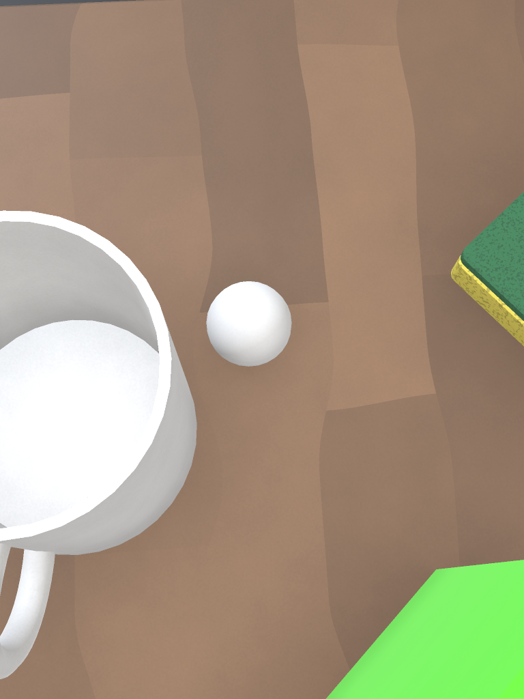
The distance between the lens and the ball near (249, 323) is 314 millimeters.
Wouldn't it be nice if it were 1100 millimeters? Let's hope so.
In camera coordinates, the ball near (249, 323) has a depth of 314 millimeters.
